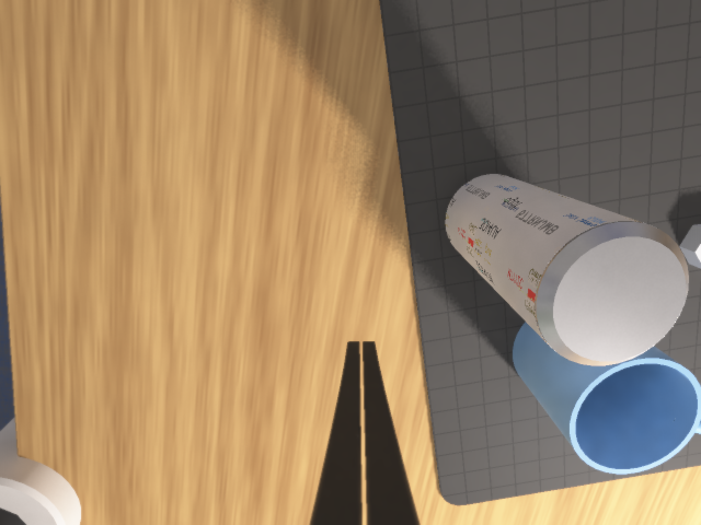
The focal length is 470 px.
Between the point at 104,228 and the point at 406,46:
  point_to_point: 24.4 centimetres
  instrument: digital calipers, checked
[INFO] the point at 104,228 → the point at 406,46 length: 24.4 centimetres
